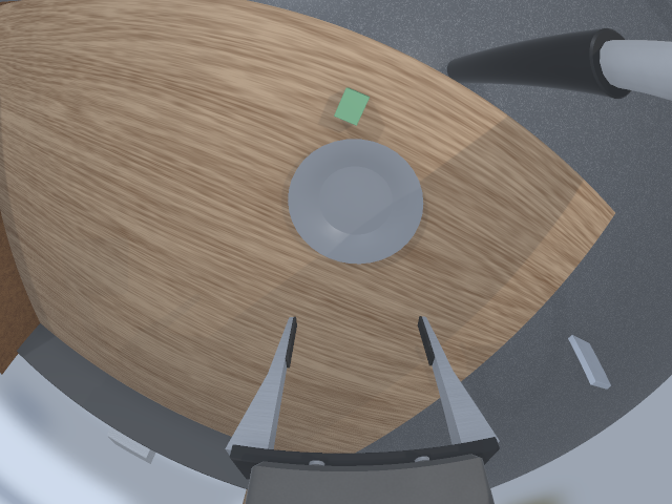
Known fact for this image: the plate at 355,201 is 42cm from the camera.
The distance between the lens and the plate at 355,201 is 42cm.
